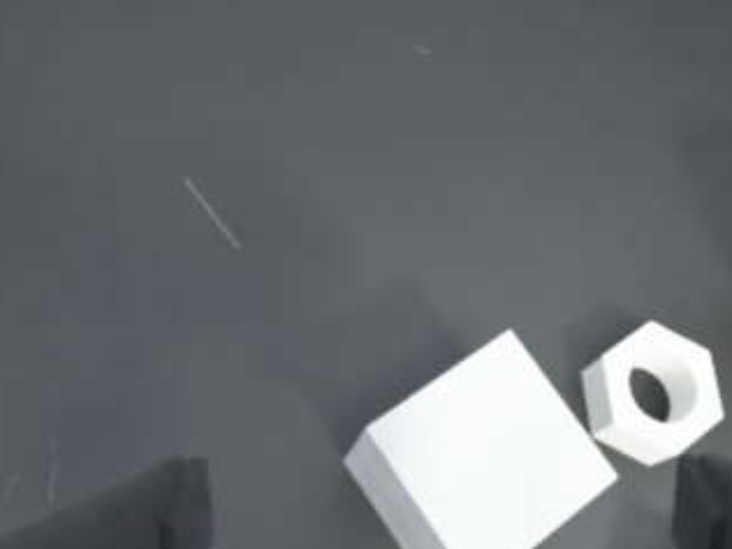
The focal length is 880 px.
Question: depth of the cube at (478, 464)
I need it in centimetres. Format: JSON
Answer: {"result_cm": 19}

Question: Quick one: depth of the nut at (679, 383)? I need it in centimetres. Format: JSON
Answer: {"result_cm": 24}

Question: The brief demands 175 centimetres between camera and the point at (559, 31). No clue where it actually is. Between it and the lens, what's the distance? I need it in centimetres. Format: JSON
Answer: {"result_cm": 29}

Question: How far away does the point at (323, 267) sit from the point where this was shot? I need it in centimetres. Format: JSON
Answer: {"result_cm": 25}

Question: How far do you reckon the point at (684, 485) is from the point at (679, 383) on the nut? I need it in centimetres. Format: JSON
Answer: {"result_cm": 13}

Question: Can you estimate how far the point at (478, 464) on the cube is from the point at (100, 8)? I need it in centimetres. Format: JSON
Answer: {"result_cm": 18}

